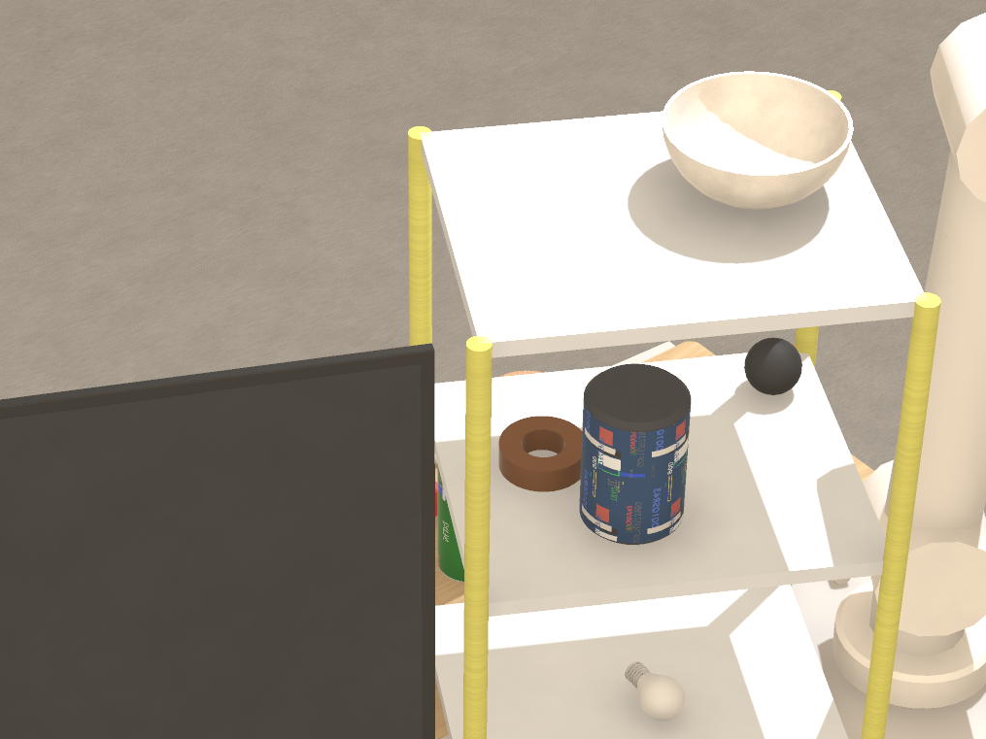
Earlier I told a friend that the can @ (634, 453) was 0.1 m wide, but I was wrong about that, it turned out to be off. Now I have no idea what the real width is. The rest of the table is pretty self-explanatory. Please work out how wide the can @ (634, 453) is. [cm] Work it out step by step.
Depth: about 209.3 cm
Edge pixels: (582, 452), (687, 456)
Apparent span = sqrt((687 - 582)^2 + (456 - 452)^2) = 105 px
Focal length: about 3030 px
True span = depth * apparent span / focal length = 209.3 * 105 / 3030 = 7.3 cm
